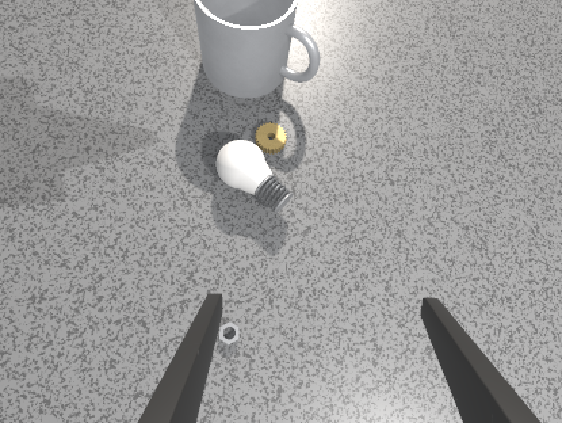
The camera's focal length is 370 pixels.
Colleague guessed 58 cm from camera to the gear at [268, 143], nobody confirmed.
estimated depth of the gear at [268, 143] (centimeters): 37
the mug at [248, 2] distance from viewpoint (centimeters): 38
